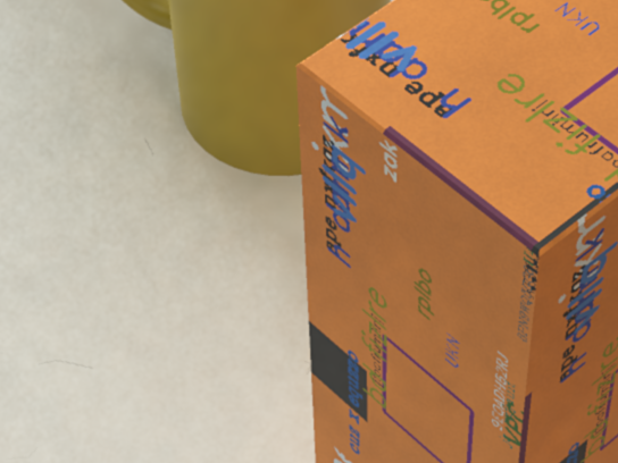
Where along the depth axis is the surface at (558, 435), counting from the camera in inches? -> About 17.6 inches.
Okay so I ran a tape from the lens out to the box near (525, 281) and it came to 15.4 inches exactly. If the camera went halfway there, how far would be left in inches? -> 7.7 inches.
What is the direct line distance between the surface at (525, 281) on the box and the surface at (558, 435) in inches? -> About 2.6 inches.
